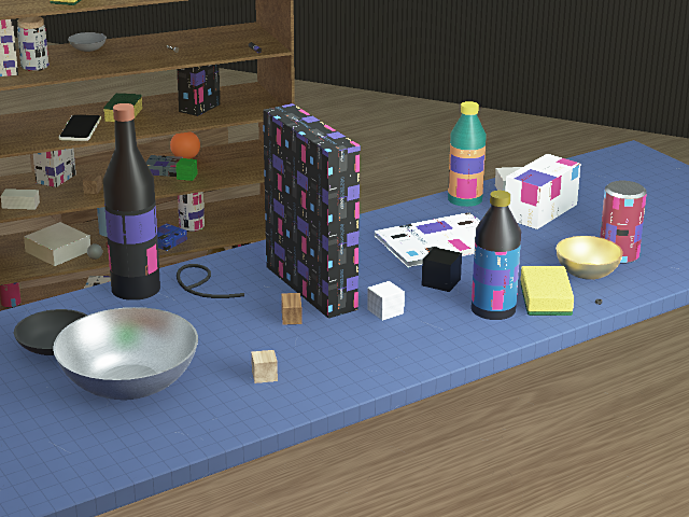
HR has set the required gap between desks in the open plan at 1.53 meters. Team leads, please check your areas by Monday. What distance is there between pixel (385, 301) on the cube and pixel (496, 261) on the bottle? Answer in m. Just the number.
0.17
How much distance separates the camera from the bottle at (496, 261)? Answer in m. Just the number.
2.03
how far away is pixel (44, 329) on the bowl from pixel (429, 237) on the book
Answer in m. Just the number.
0.66
